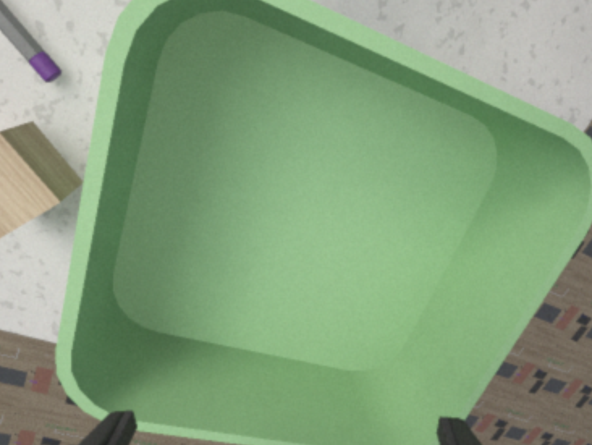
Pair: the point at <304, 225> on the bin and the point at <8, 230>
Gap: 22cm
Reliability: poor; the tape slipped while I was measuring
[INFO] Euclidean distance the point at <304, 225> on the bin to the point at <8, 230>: 15.8cm
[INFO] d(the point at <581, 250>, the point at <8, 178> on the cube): 164.6cm
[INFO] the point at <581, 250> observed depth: 142.1cm
